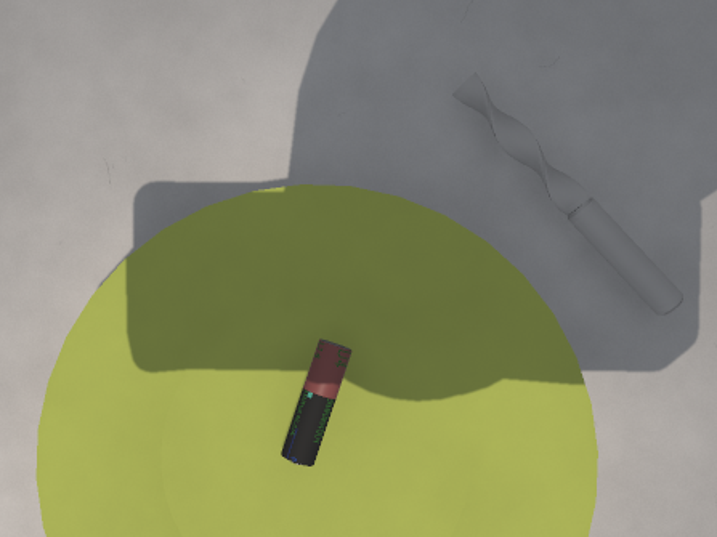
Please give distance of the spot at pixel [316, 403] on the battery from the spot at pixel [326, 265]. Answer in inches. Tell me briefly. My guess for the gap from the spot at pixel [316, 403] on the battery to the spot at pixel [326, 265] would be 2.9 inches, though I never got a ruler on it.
roughly 2.2 inches
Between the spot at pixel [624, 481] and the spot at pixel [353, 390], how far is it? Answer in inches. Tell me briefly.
Somewhere around 4.8 inches.
